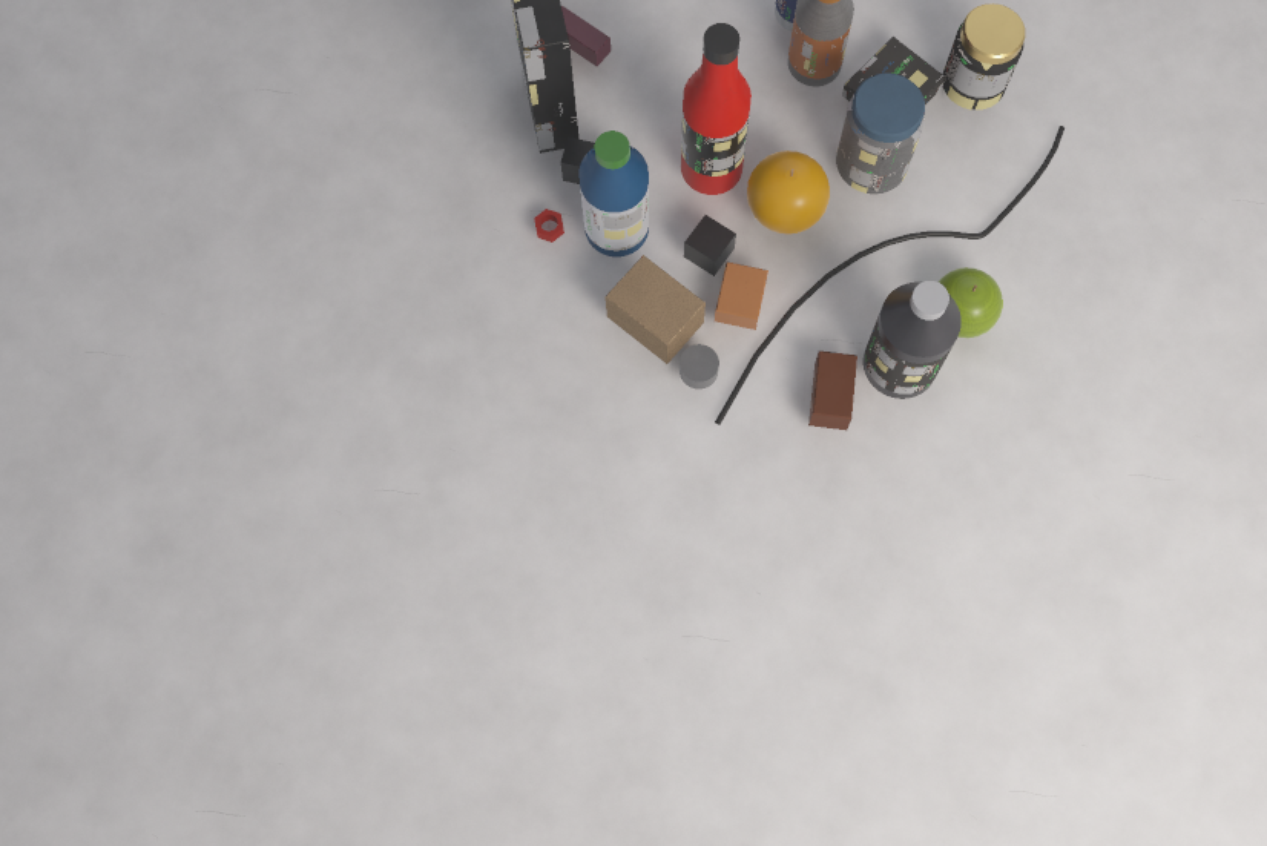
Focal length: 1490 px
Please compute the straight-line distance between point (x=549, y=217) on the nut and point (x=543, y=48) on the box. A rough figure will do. Roughly 0.2 meters.
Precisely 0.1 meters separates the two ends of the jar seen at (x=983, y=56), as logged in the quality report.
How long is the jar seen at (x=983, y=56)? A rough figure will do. 0.1 meters.
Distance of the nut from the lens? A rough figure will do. Roughly 1.3 meters.
